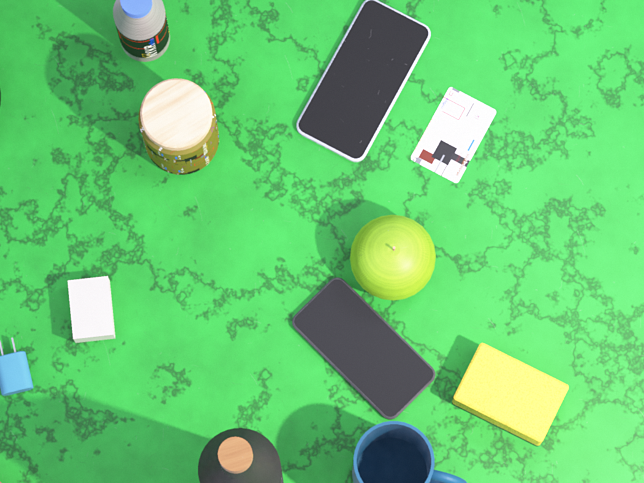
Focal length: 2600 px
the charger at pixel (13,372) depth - 8.4 feet.
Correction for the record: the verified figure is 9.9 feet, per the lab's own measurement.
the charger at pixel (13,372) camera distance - 9.9 feet.
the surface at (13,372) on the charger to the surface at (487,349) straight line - 1.8 feet.
